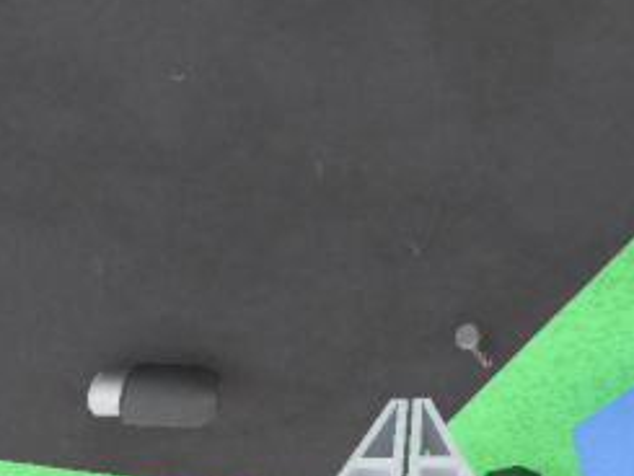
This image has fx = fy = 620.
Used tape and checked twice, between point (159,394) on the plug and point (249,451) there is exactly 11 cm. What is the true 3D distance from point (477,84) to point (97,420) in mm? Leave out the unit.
298
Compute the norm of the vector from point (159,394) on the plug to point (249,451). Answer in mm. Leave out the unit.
110
